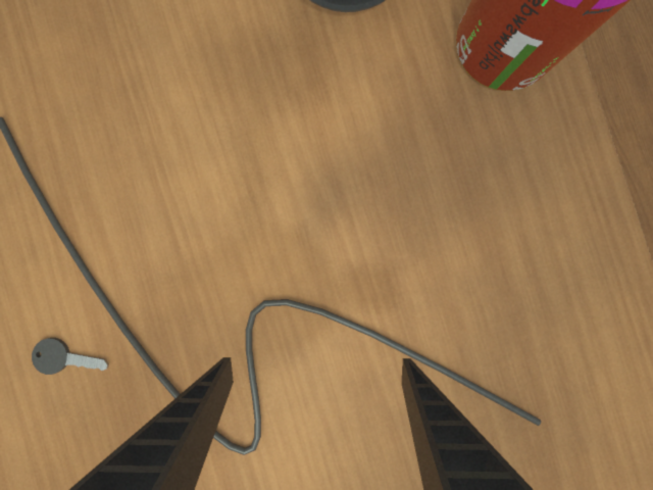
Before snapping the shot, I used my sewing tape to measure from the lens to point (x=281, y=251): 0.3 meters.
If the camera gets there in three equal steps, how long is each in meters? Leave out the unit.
0.1
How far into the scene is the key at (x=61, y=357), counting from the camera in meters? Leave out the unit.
0.299
